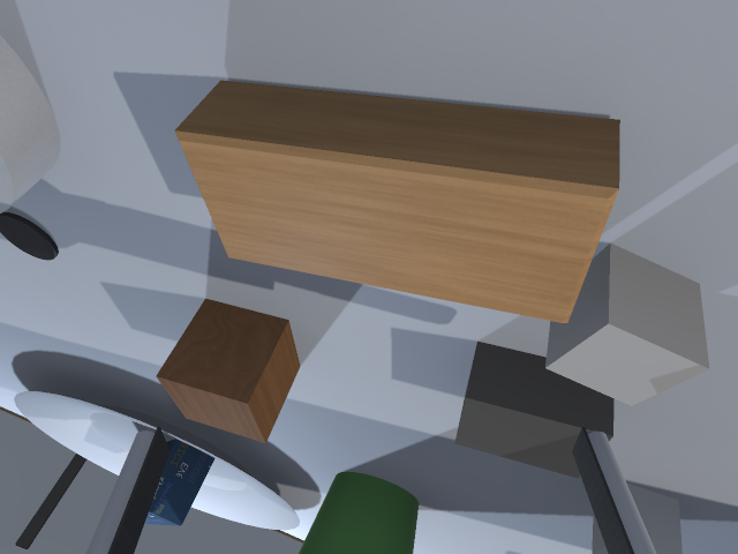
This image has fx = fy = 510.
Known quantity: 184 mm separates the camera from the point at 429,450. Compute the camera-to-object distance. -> 184 mm.
